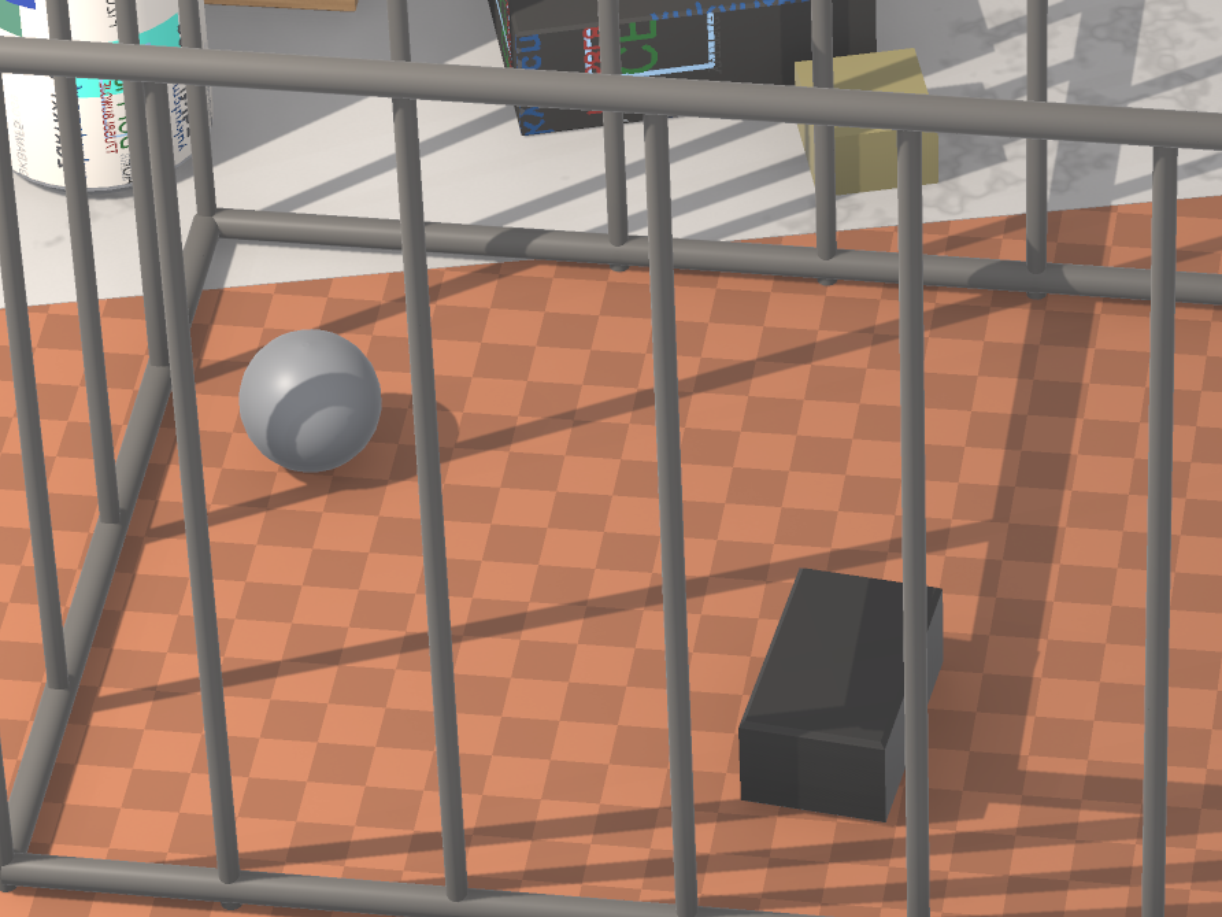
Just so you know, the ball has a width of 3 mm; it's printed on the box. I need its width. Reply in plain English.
3 mm can't be right. It looks like about 3 centimeters.

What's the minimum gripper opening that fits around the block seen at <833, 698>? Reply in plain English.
It's about 3 centimeters across.

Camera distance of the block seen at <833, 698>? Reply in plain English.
Looks like 154 centimeters.

